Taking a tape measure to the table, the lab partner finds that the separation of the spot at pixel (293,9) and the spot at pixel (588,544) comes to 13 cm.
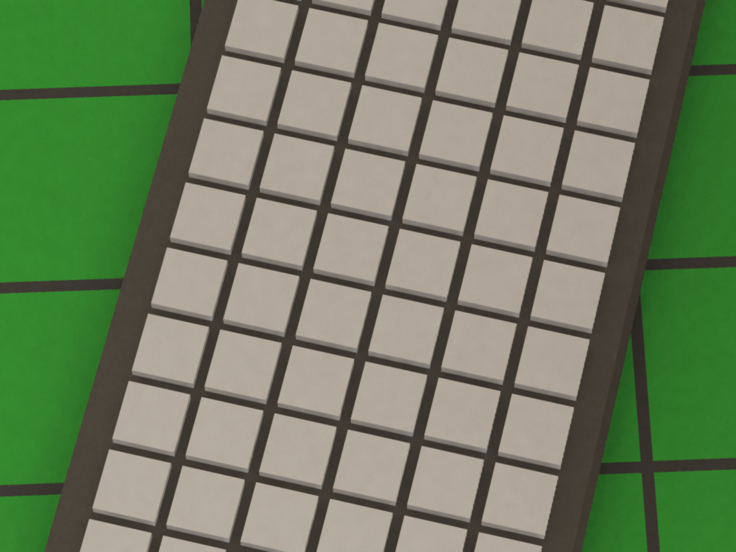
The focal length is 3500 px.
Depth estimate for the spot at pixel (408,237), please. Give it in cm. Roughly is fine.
72

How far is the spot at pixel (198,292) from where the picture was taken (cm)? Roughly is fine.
71

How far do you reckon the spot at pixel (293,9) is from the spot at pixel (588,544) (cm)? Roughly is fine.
13

